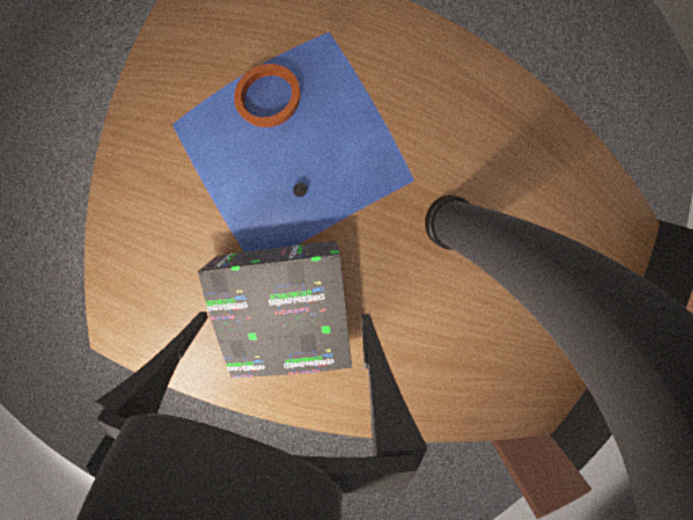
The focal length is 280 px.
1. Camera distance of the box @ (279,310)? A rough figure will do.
37 cm
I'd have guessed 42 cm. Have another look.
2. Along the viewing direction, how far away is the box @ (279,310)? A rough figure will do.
37 cm
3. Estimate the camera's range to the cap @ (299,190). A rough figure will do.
39 cm
